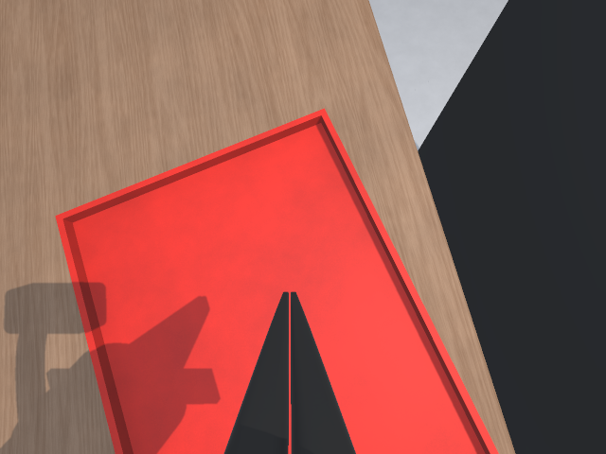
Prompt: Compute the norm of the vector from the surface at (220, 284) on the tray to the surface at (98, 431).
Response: 12.9 cm.

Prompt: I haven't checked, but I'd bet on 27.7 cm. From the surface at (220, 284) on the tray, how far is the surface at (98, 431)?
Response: 12.9 cm.

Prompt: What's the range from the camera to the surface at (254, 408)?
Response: 8 cm.

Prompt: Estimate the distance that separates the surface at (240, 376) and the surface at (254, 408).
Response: 18.4 cm.

